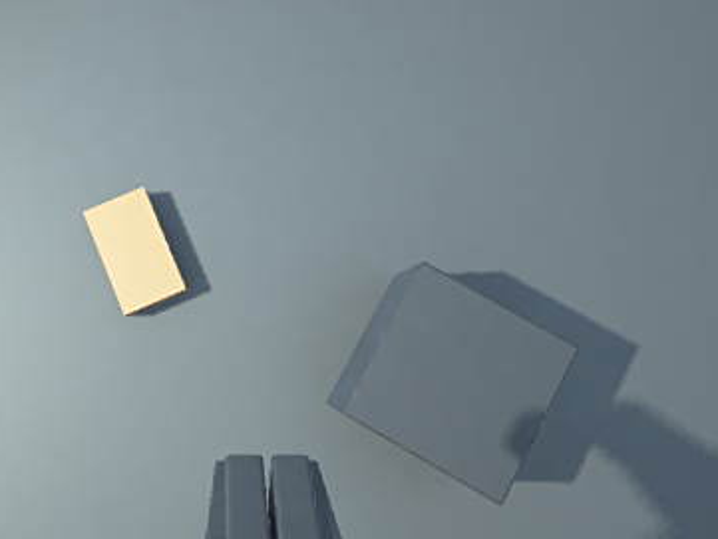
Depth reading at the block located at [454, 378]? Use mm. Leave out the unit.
241

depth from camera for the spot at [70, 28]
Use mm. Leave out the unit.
283

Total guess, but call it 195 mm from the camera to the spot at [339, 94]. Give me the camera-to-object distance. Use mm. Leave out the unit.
295

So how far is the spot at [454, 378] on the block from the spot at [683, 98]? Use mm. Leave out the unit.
145

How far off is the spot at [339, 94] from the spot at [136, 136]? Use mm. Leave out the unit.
74

